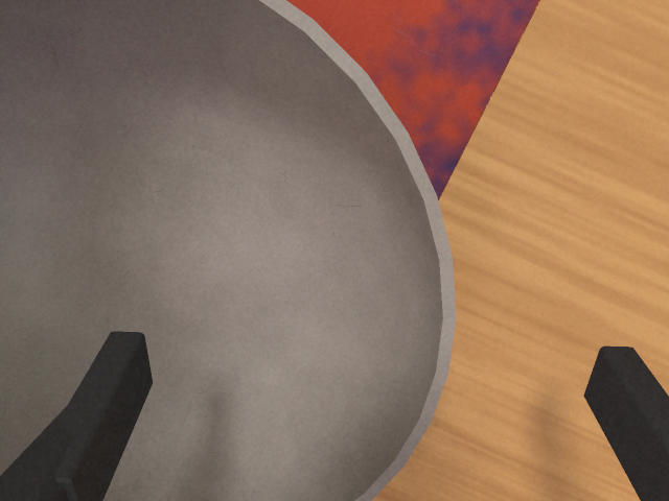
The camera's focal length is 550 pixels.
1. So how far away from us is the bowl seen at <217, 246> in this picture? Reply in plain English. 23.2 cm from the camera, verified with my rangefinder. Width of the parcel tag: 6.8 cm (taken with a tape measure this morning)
No need to estimate: it's 23.2 cm.
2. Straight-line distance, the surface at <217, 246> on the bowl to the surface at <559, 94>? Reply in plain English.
I get 14.6 cm.
